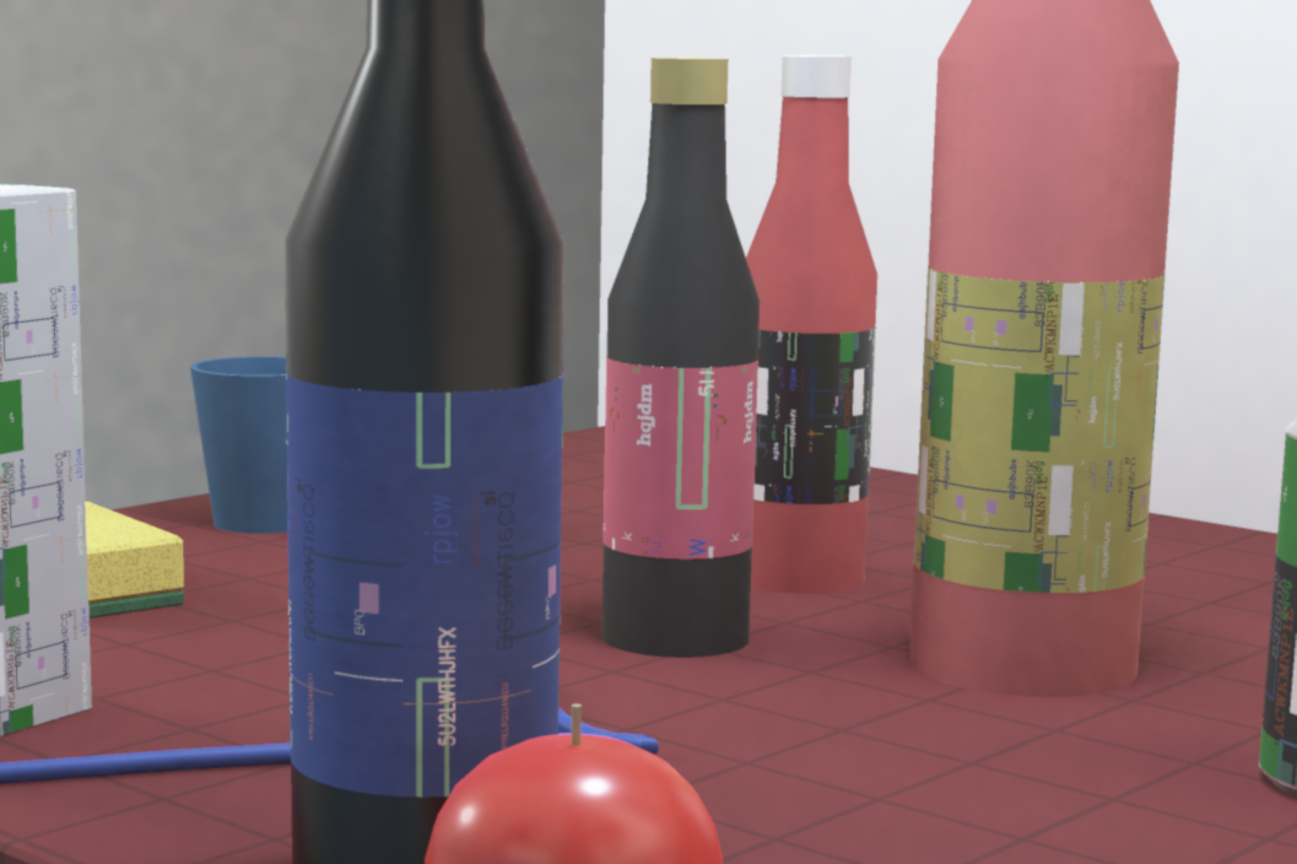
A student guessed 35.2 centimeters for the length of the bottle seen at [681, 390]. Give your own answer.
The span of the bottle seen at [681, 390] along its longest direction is 23.1 centimeters.
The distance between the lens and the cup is 113.7 centimeters.
